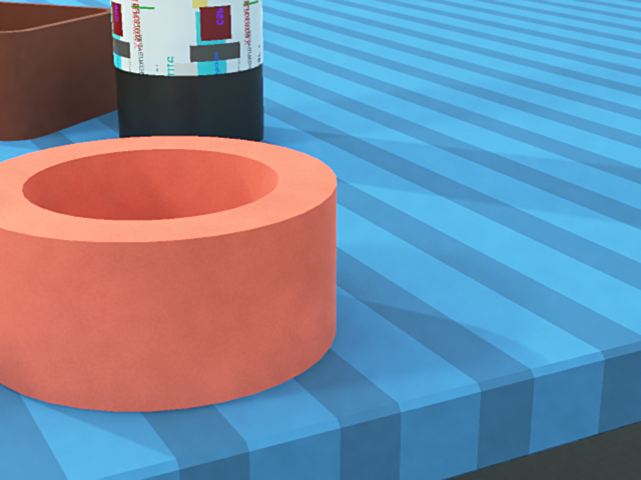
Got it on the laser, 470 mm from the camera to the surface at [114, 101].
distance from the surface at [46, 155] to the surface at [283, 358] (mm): 82
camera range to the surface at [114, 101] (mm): 470
